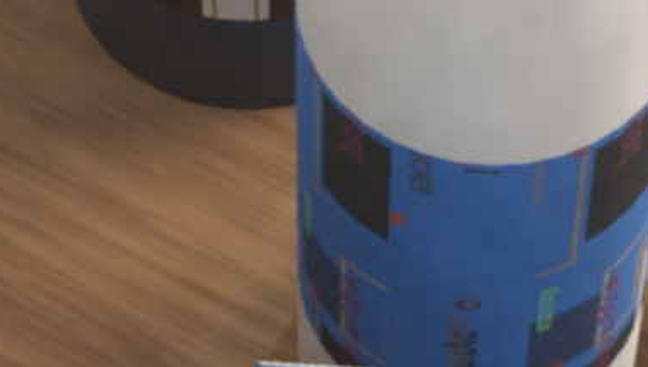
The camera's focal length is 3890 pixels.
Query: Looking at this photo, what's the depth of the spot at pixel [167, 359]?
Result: about 88.3 cm
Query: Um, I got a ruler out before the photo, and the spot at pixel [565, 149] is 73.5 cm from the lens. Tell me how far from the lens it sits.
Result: 73.5 cm
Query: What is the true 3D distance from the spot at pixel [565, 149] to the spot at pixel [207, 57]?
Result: about 17.9 cm
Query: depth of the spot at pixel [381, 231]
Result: about 77.1 cm
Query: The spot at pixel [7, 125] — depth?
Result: about 91.4 cm
